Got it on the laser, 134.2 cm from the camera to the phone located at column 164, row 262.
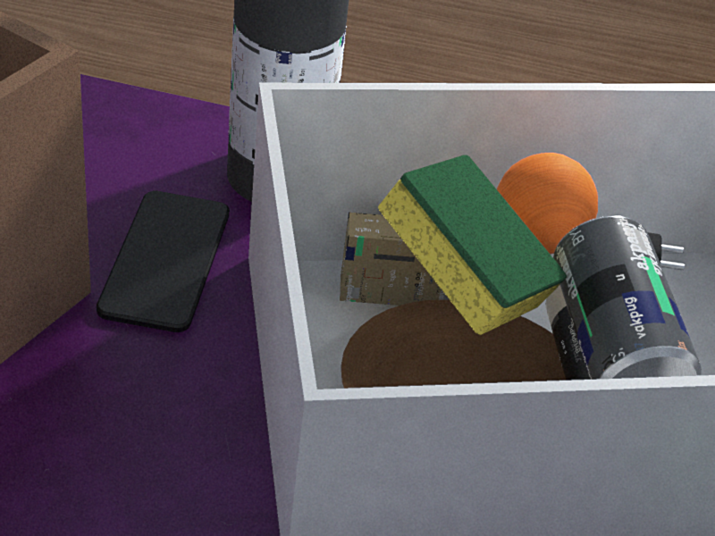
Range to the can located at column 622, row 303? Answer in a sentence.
Relative to the camera, the can located at column 622, row 303 sits at a depth of 106.3 cm.
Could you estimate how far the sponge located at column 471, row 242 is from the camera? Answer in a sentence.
The distance between the lens and the sponge located at column 471, row 242 is 108.2 cm.
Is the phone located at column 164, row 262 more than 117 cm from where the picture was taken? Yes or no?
Yes
